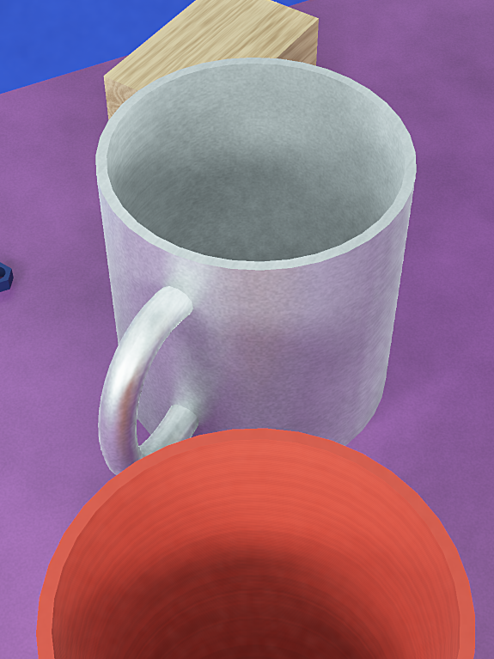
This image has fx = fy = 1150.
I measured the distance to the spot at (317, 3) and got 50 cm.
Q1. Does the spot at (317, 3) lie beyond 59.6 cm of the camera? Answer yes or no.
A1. no

